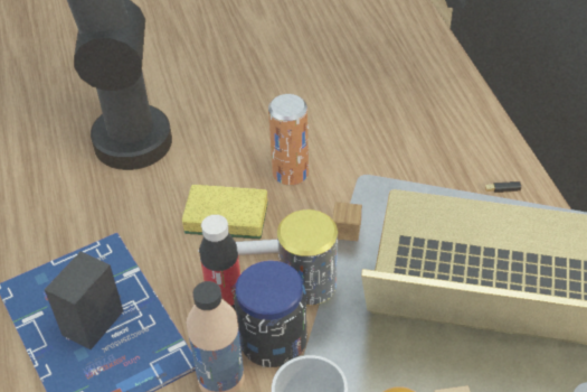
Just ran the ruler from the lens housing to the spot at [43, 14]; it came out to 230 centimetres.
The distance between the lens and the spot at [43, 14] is 230 centimetres.
